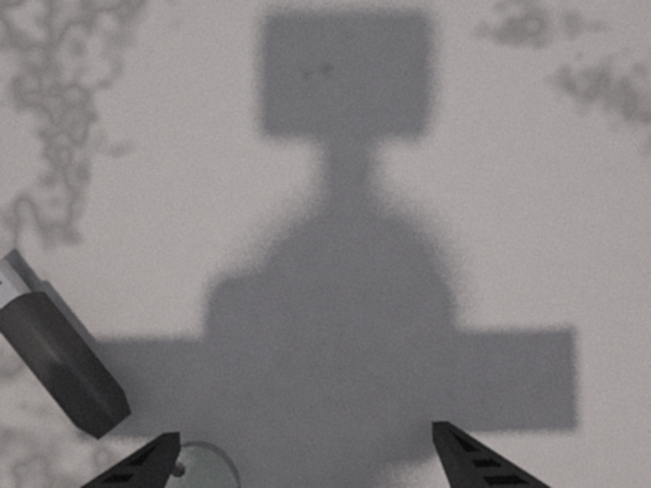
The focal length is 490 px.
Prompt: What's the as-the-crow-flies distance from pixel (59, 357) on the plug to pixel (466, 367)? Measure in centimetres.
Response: About 10 cm.

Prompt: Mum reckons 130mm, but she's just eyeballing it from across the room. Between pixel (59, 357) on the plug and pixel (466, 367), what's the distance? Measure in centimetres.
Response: My estimate is 10 cm.

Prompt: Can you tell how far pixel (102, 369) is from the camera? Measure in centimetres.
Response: Depth: 12.4 cm.

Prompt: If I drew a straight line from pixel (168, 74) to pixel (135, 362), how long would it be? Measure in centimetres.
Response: It's about 7.7 cm.

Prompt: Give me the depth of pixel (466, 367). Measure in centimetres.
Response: Roughly 12.6 cm.

